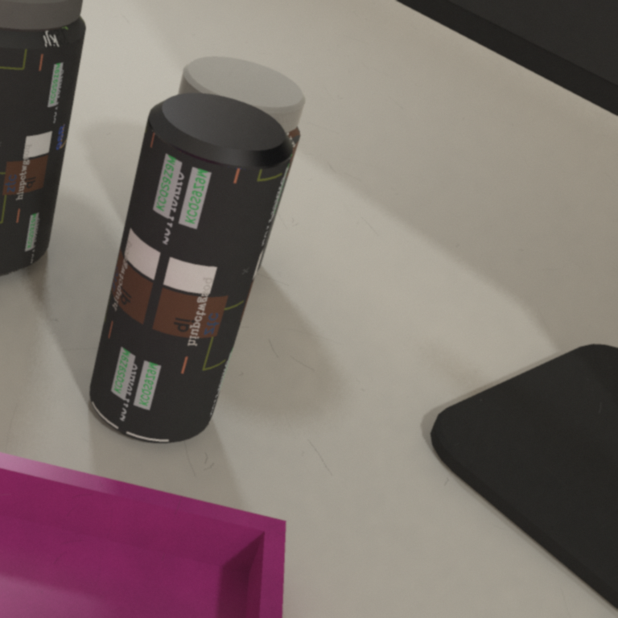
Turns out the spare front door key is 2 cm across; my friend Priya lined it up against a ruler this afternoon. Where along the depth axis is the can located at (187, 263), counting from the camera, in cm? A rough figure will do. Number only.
37
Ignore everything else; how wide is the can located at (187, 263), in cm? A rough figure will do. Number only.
5
